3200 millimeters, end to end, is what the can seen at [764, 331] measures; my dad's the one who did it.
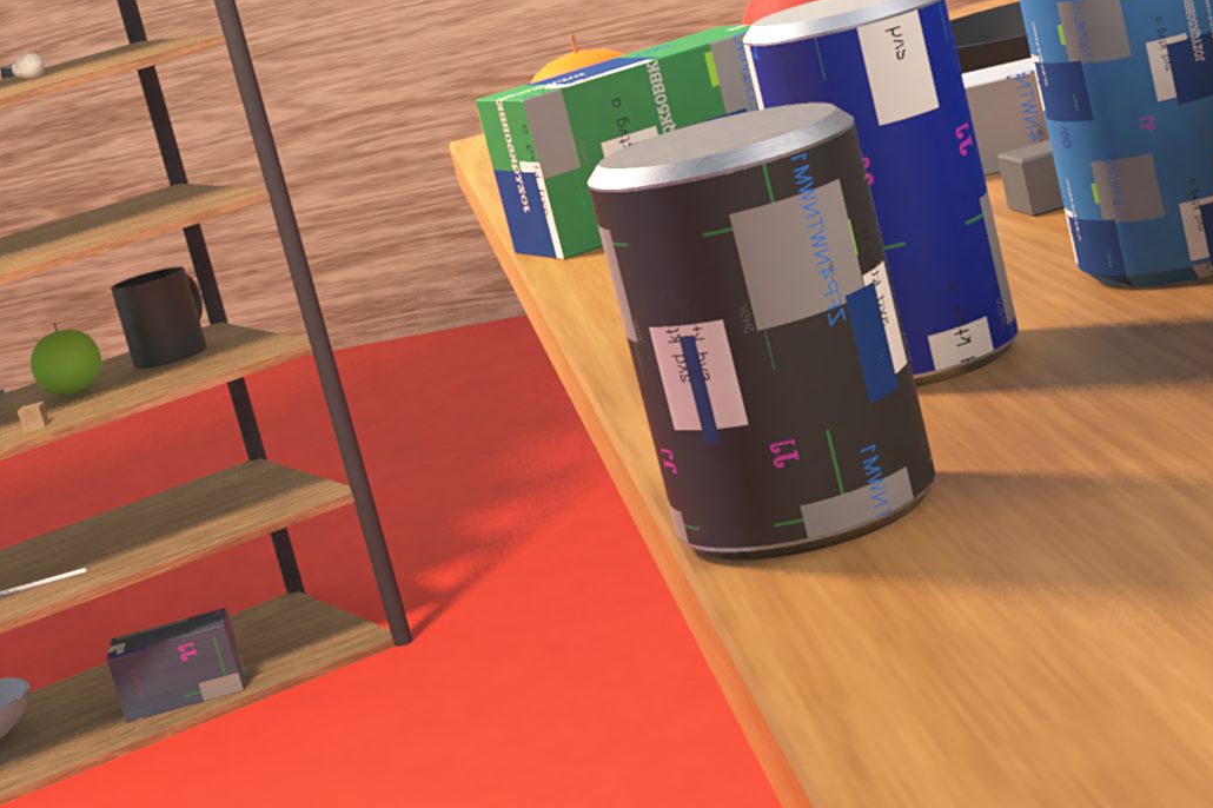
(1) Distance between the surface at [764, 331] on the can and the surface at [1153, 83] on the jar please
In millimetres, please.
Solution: Somewhere around 247 millimeters.
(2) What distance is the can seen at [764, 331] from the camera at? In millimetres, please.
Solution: Roughly 695 millimeters from the viewpoint.
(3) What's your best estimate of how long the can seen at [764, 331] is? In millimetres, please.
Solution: About 122 millimeters, going by the photo. Is 3200 millimeters a typo?
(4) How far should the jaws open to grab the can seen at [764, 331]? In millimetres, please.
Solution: That'd be about 72 millimeters.
